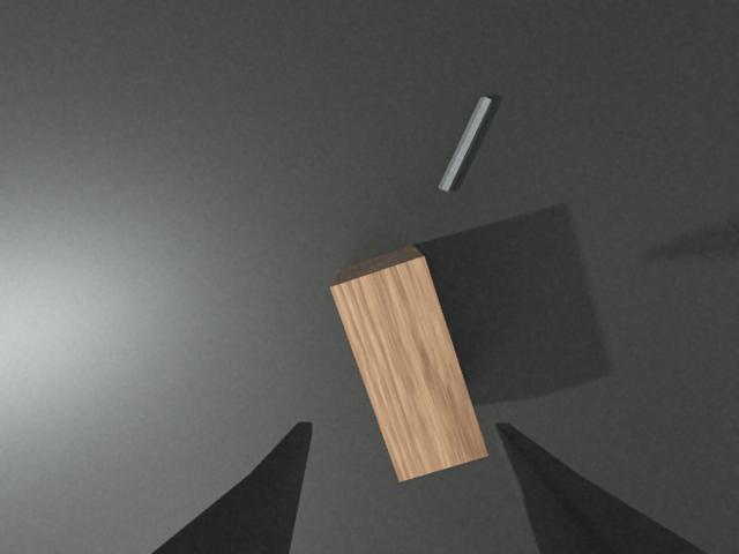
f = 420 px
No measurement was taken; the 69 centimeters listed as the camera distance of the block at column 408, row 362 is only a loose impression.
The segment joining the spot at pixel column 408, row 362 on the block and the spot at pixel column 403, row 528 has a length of 15.4 centimeters.
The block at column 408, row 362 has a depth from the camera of 19.5 centimeters.
